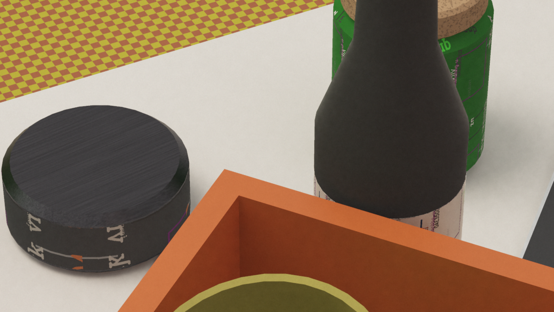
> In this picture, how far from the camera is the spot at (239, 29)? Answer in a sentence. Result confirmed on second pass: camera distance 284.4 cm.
The depth is 284.4 cm.
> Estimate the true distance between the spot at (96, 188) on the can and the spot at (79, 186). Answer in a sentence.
It comes to 0.9 cm.
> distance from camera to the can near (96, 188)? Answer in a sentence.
The camera is 116.5 cm from the can near (96, 188).
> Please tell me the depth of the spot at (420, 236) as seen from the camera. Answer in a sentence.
That's 98.7 cm.
